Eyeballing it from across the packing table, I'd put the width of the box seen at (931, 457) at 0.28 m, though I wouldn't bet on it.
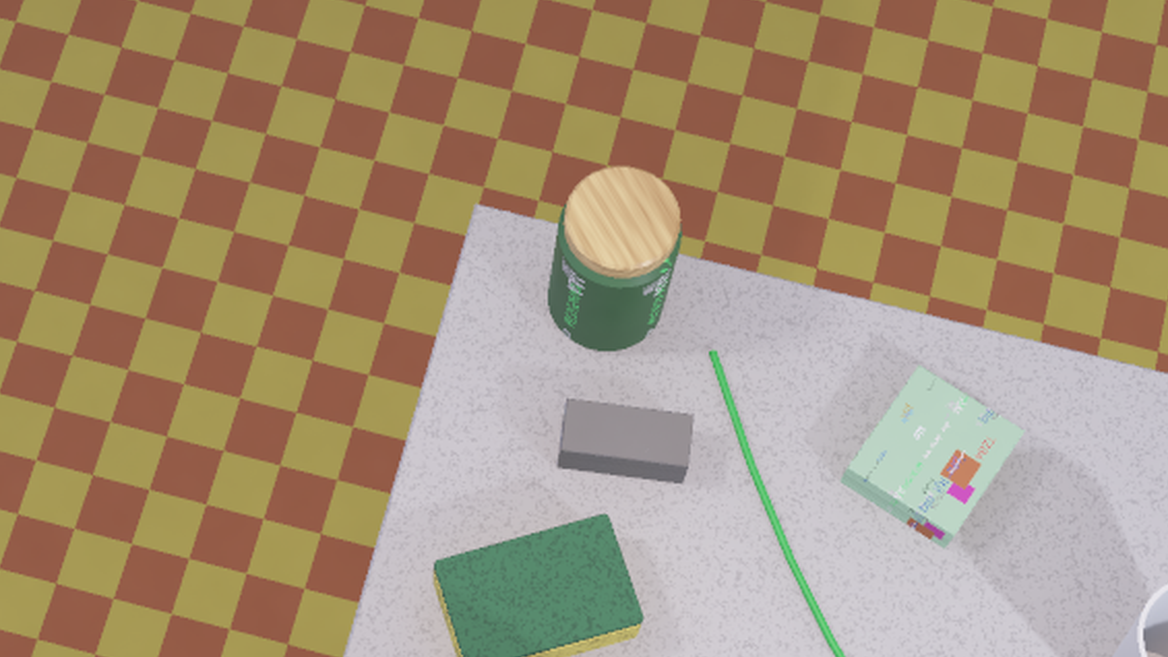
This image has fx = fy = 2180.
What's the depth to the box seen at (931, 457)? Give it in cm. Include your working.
True span: about 7.6 cm
Edges: (880, 421), (983, 490)
Apparent span = sqrt((983 - 880)^2 + (490 - 421)^2) = 124 px
Distance from the camera = focal length * true span / apparent span = 2180 * 7.6 / 124 = 133.6 cm
